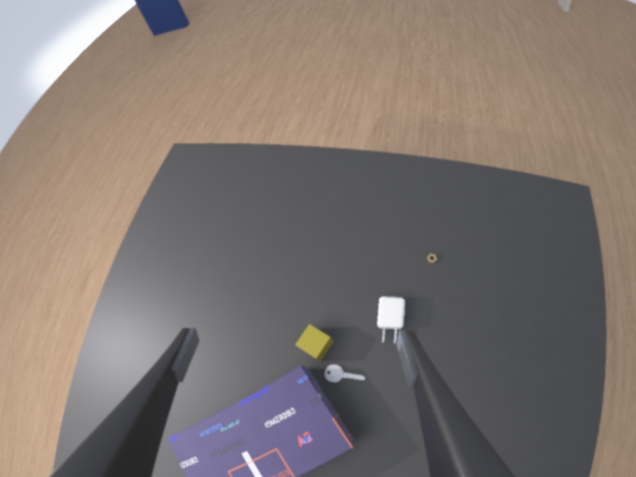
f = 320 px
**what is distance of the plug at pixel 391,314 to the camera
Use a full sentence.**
The range from the camera to the plug at pixel 391,314 is 32.8 cm.

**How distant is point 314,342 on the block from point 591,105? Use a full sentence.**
The Euclidean distance from point 314,342 on the block to point 591,105 measures 194.1 cm.

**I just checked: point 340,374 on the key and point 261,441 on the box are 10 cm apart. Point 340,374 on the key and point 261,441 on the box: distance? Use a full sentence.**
A straight line from point 340,374 on the key to point 261,441 on the box would be 10 cm long.

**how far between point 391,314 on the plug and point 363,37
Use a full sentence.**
The segment joining point 391,314 on the plug and point 363,37 has a length of 178.2 cm.

